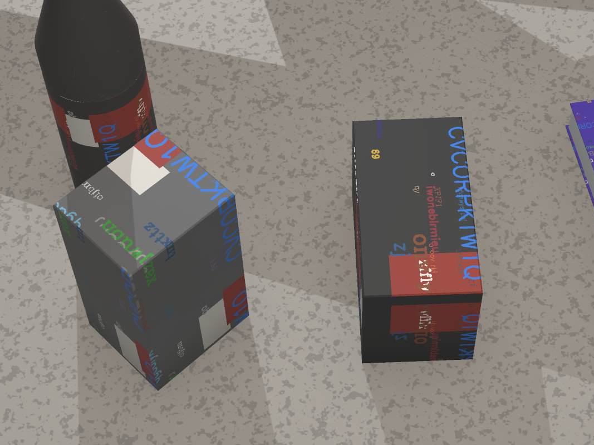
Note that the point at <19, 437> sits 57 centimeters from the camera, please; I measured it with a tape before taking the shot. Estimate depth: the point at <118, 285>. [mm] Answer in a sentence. The depth is 522 millimetres.
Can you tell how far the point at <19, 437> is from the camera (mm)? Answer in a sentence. I'll go with the given 570 millimetres.
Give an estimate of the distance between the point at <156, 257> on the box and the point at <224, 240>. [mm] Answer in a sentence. It comes to 39 millimetres.
